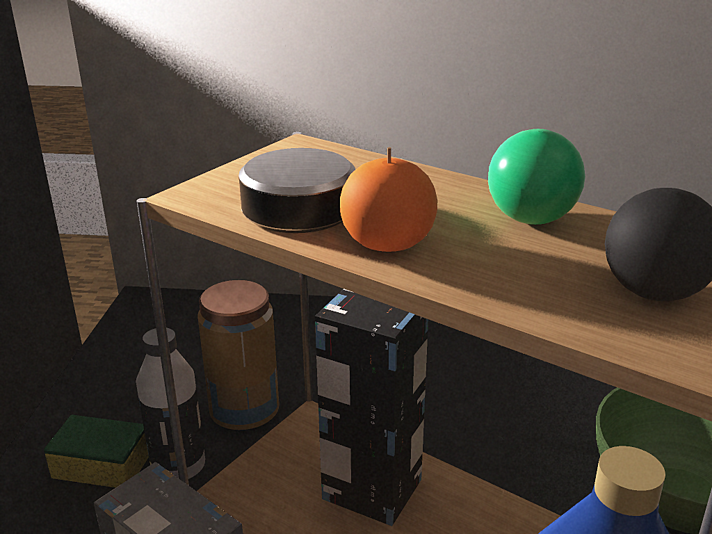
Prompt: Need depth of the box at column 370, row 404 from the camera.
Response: 67.7 cm.

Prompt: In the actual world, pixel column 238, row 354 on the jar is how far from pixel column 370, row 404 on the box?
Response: 19.5 cm.

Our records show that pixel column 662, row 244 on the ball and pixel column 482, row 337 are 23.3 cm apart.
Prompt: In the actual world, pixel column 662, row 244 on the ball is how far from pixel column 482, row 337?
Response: 23.3 cm.

